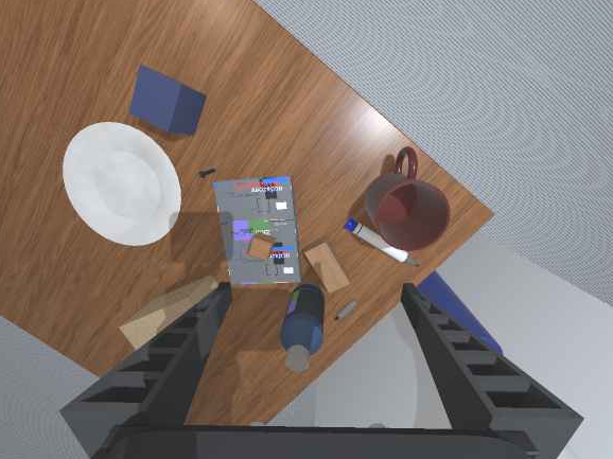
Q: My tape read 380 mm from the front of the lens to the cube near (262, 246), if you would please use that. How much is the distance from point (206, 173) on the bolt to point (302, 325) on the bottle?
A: Around 274 mm
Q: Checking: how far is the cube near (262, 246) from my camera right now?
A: 380 mm
